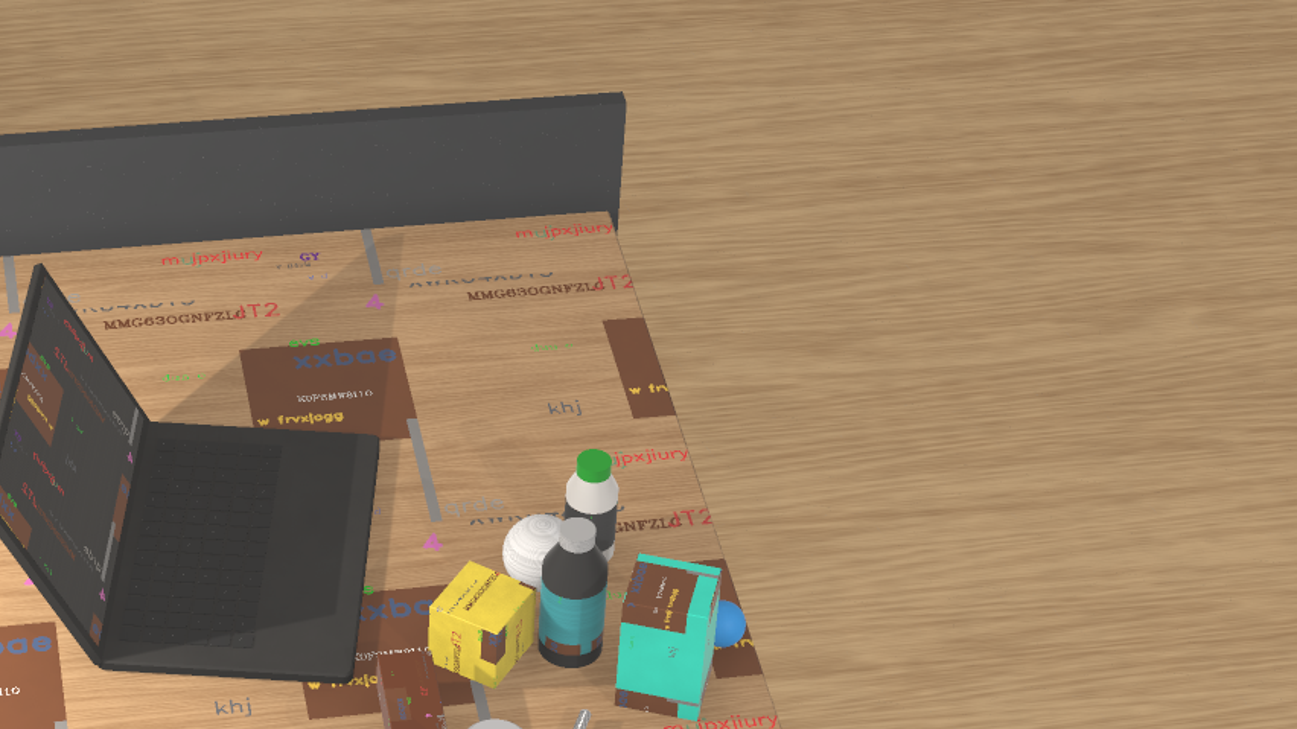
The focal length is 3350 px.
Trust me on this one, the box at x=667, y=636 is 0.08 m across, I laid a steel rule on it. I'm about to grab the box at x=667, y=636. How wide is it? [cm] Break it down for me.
Physical size = 8.0 cm, as given
Answer: 8.0 cm
